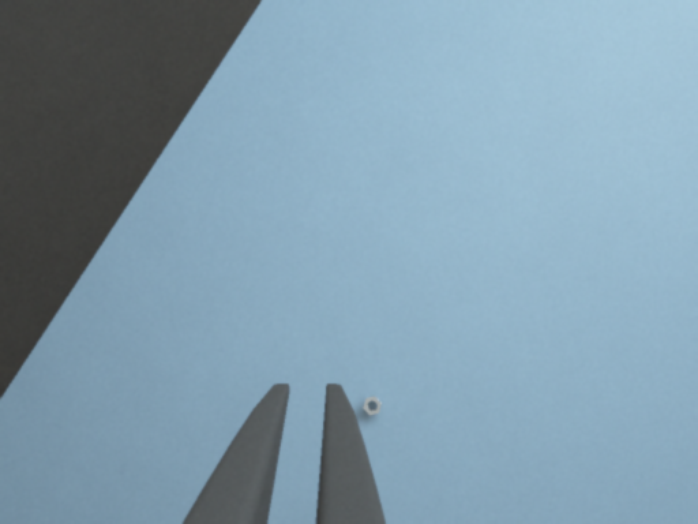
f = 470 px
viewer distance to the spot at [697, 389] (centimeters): 35.5
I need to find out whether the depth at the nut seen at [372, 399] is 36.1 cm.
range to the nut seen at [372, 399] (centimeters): 37.7
